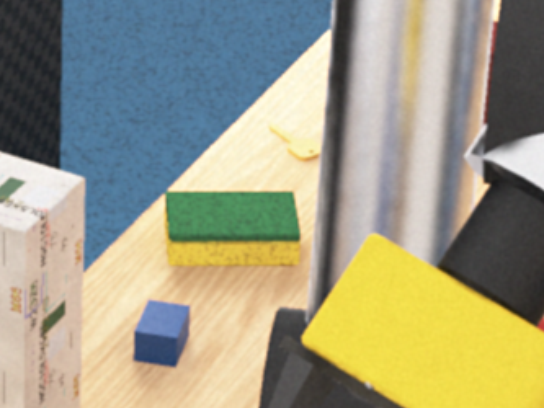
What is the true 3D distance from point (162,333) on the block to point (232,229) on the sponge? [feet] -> The direct distance between point (162,333) on the block and point (232,229) on the sponge works out to 0.4 ft.
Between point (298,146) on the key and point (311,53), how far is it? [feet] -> Straight-line distance, point (298,146) on the key to point (311,53): 0.5 ft.
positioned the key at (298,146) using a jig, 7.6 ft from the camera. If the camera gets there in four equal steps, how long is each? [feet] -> It works out to 1.9 ft.
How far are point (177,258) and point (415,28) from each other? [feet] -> From point (177,258) to point (415,28) it is 1.8 ft.
